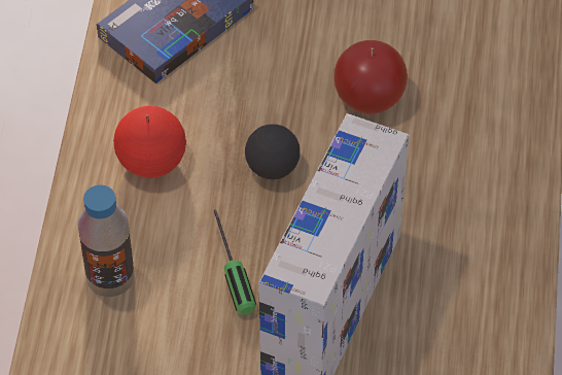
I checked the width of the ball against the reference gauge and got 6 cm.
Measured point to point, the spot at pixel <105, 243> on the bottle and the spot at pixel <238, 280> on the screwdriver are 16 cm apart.
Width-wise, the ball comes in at 6 cm.
